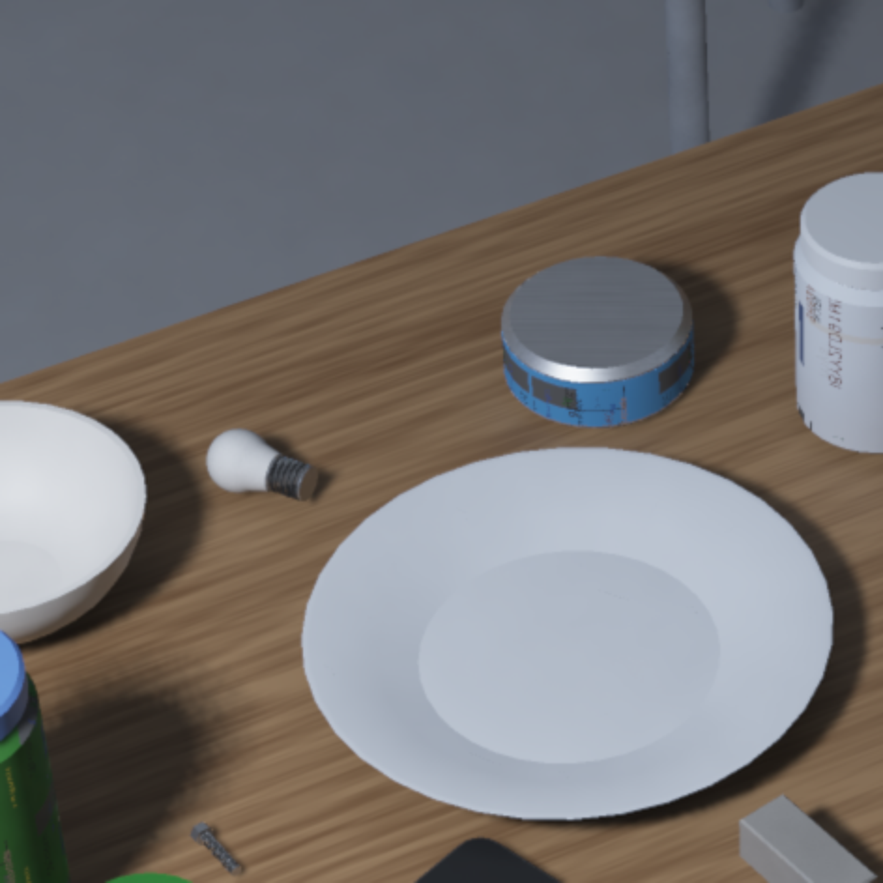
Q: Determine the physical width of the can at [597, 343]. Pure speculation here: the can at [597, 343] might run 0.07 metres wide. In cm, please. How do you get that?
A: Distance ~ 201.4 cm
Edges: (502, 342), (693, 342)
Size in pixels = 693 - 502 = 191 px
Focal length ~ 4570 px
Actual size = distance * size in pixels / focal length = 201.4 * 191 / 4570 = 8.4 cm
